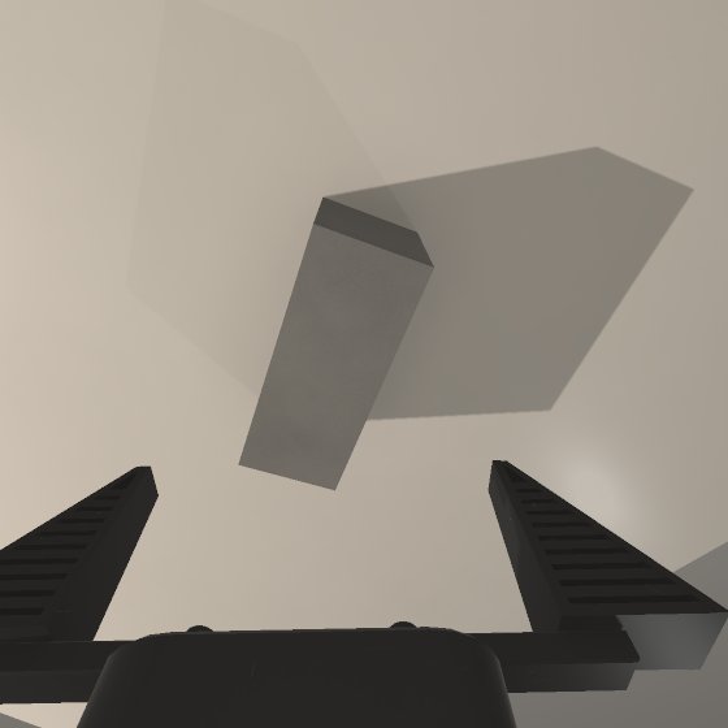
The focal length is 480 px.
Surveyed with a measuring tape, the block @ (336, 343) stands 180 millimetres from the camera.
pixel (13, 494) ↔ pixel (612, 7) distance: 375 millimetres
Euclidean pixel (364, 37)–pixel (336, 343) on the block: 114 millimetres
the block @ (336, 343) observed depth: 180 millimetres
